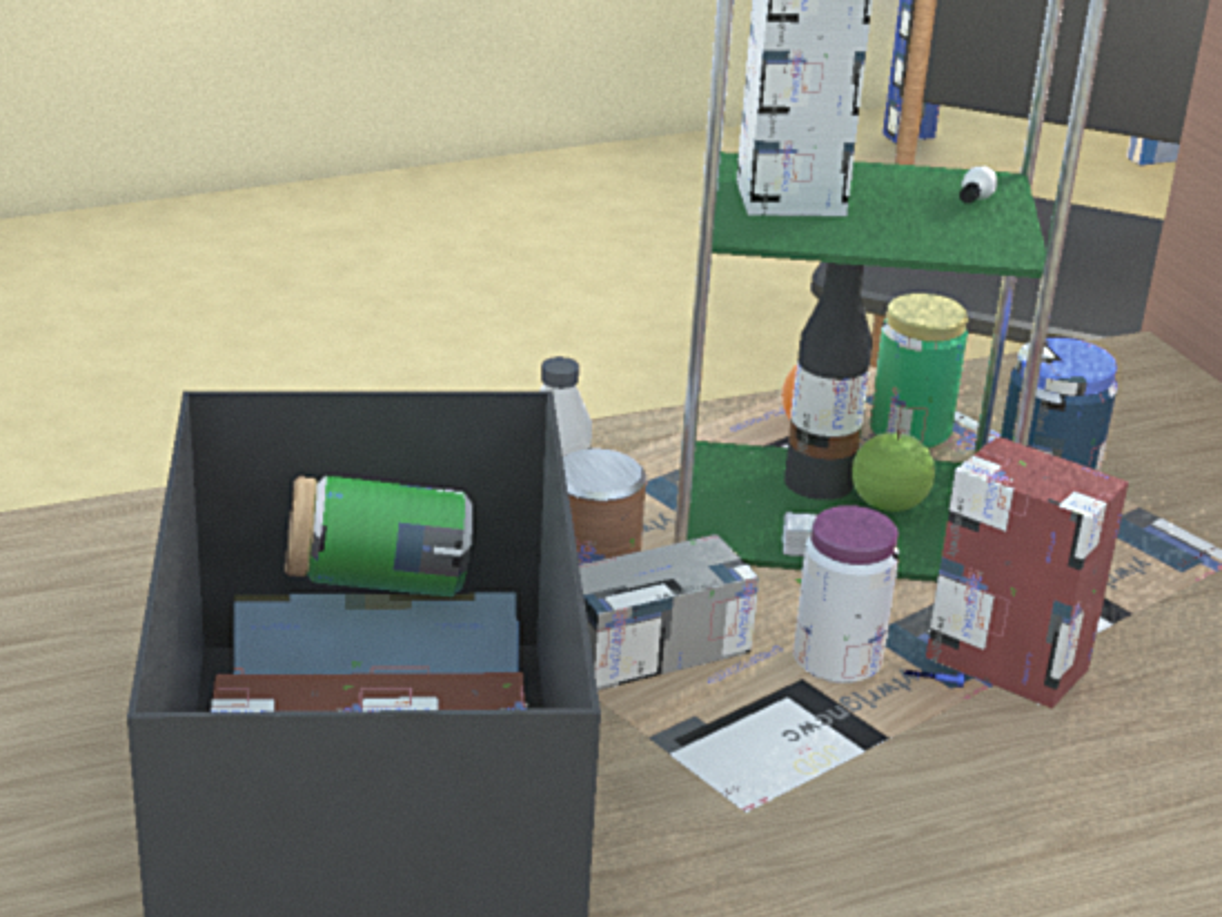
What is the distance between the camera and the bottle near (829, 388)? Roughly 172 cm.
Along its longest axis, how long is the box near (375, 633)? Roughly 20 cm.
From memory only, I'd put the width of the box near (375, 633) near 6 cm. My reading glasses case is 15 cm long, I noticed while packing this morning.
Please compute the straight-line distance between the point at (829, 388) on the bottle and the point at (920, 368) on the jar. Roughly 14 cm.
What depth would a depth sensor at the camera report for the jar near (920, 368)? Roughly 182 cm.
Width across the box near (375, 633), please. Roughly 5 cm.
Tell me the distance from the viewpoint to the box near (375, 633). Roughly 145 cm.
